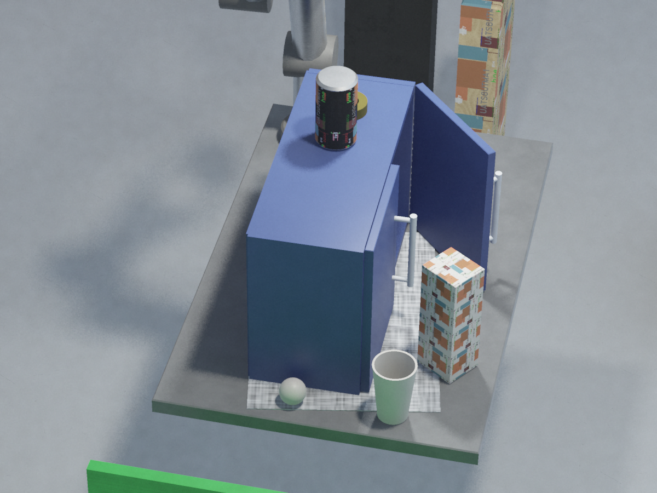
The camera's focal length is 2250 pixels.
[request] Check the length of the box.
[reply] The longest visible dimension of the box is 0.22 m.
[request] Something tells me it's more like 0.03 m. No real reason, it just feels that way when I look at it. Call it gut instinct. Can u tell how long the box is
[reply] The span of the box along its longest direction is 0.22 m.
